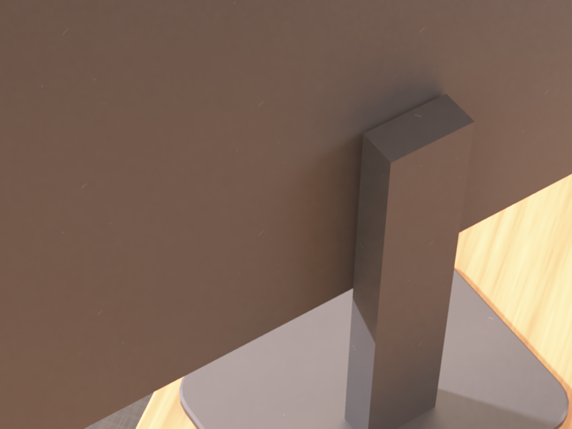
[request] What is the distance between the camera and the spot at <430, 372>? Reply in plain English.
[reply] The spot at <430, 372> has a depth from the camera of 1060 mm.
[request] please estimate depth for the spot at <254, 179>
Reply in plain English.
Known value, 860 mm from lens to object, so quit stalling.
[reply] The distance from the camera to the spot at <254, 179> is 860 mm.
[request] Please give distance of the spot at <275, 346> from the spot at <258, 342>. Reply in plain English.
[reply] Between the spot at <275, 346> and the spot at <258, 342>, the distance is 12 mm.
